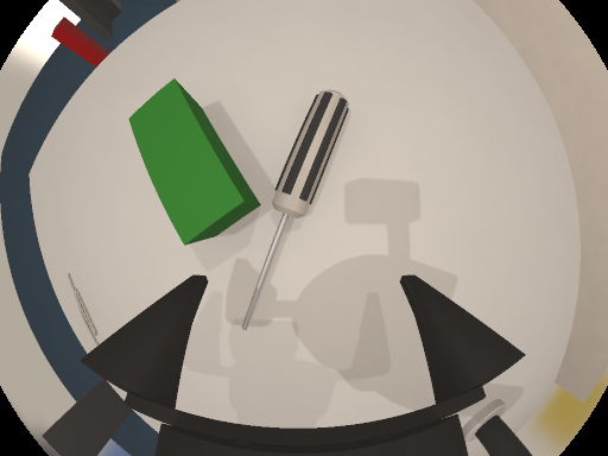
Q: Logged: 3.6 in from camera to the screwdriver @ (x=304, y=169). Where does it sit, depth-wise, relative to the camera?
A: 3.6 in
